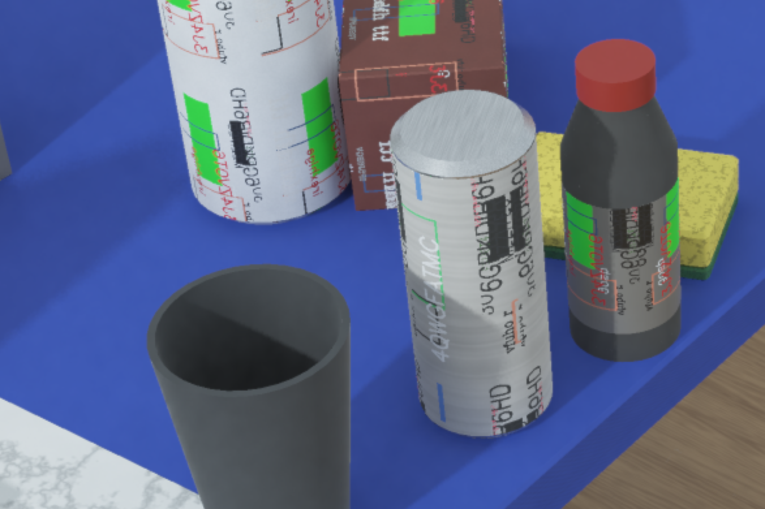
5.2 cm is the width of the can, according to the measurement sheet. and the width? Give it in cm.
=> 5.2
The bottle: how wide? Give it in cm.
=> 4.5
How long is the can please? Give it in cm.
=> 13.8
